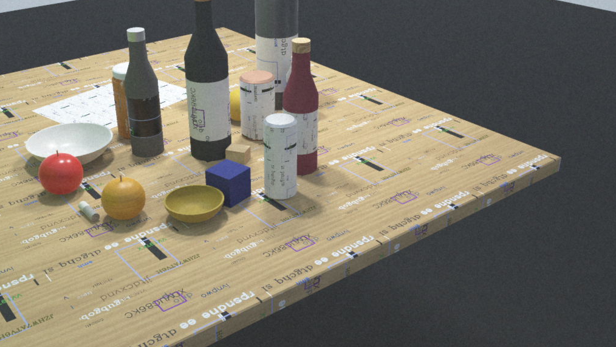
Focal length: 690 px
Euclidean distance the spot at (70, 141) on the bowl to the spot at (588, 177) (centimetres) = 229.6
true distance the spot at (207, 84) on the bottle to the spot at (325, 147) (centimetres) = 26.1
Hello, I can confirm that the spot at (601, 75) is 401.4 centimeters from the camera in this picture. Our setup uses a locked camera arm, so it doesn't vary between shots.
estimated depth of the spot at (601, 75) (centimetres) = 401.4
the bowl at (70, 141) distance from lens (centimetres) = 127.6
